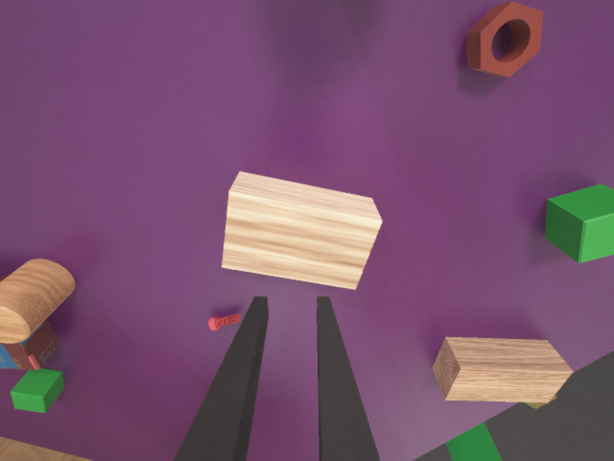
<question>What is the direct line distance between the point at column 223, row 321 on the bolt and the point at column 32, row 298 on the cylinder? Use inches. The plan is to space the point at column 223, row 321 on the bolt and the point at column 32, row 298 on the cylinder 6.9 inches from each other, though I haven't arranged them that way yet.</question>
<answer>5.8 inches</answer>
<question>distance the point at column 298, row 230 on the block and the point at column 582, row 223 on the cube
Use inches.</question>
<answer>7.6 inches</answer>
